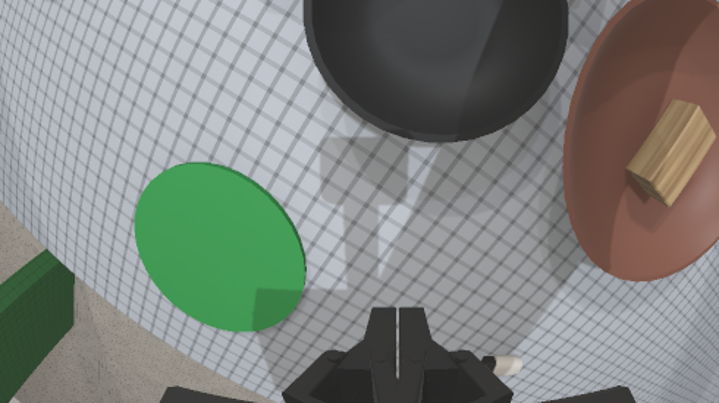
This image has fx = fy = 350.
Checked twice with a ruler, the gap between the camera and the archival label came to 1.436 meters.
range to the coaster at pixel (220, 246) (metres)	0.171
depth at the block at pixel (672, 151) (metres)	0.113
